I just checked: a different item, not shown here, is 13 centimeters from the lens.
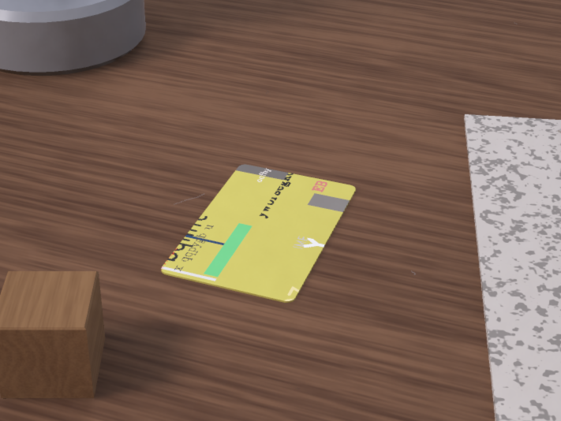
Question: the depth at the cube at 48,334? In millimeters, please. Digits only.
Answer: 324

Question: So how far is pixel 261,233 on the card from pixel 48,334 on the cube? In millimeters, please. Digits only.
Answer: 118

